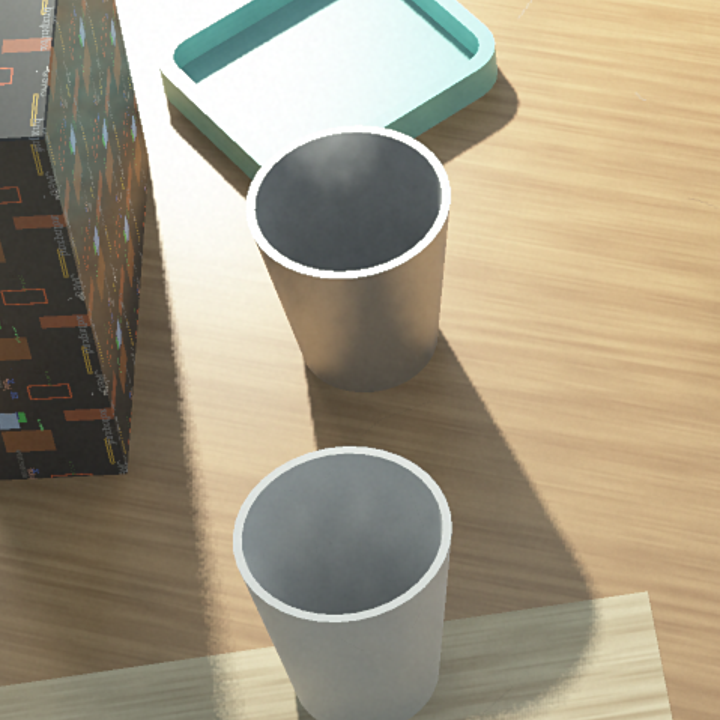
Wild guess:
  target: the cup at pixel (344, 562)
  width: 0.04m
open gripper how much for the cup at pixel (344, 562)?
Probably around 0.07m.

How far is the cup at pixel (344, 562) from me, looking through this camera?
Its depth is about 1.28m.

